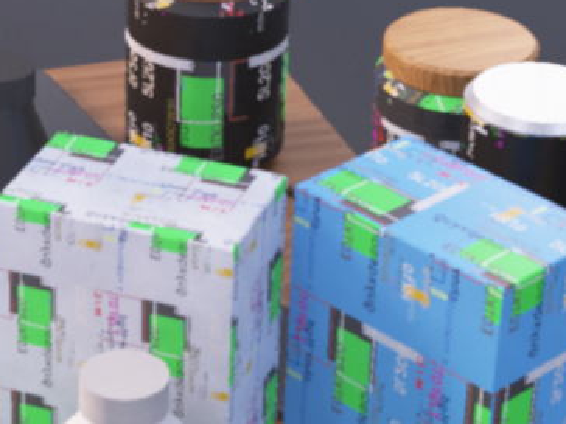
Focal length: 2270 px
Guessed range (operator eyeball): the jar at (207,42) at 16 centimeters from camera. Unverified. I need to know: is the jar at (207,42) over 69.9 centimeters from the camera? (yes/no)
Yes.
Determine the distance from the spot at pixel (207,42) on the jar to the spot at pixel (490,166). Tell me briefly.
Somewhere around 19.8 centimeters.
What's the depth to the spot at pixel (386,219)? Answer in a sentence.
That's 79.6 centimeters.
